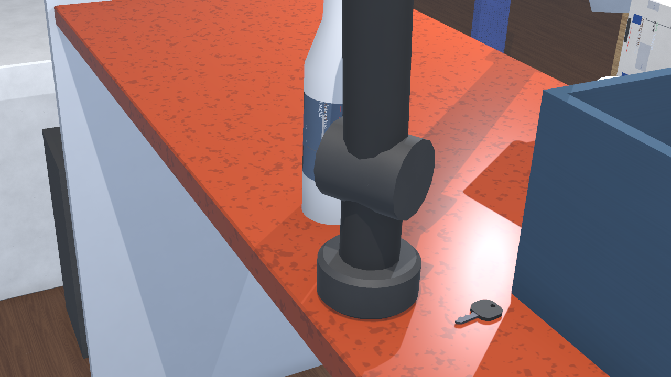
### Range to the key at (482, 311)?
0.646m

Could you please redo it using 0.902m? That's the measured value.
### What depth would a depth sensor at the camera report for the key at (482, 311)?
0.902m

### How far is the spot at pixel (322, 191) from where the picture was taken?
0.873m

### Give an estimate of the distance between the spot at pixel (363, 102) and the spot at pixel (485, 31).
3.706m

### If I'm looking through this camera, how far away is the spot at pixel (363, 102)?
0.794m

